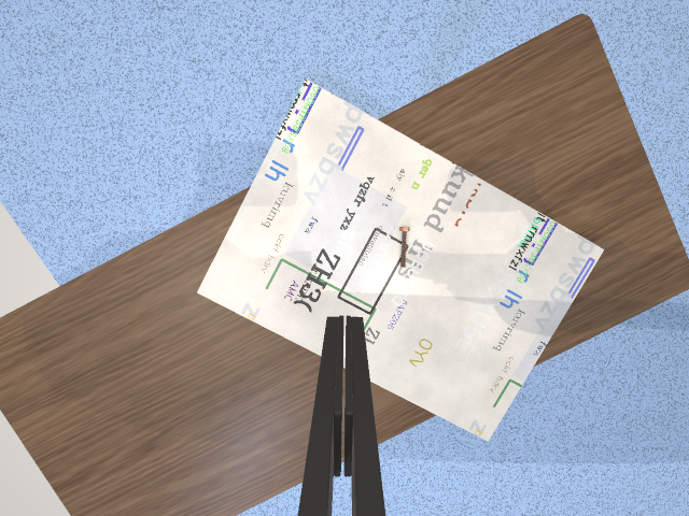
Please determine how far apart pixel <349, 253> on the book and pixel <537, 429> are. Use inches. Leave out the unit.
8.5
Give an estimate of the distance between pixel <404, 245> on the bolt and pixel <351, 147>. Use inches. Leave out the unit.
3.1
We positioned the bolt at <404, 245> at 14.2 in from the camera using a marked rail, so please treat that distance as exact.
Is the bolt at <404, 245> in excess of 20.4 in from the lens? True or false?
False.
